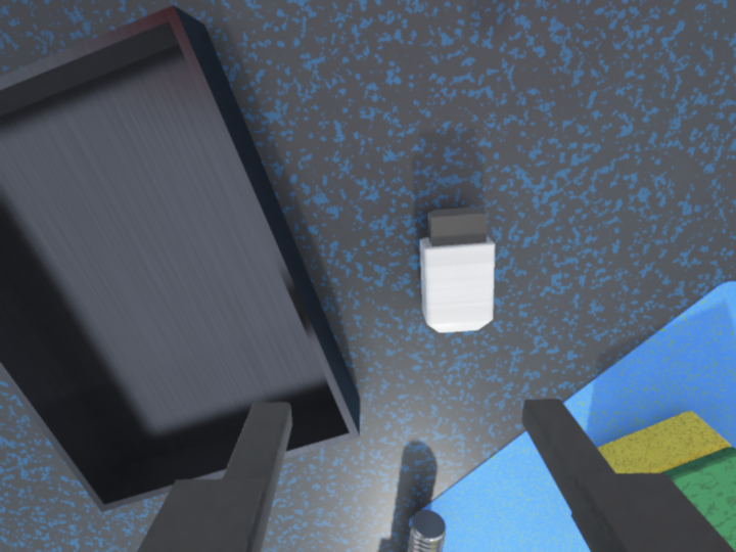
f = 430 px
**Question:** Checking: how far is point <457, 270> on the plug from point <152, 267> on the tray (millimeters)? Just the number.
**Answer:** 140

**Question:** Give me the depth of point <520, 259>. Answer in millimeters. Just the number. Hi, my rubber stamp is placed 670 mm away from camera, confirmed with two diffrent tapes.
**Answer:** 204

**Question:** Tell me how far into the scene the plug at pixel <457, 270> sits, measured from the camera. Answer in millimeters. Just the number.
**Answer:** 186

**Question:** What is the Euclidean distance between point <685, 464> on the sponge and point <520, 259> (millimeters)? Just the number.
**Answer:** 129

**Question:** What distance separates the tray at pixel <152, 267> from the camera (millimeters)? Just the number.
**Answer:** 200

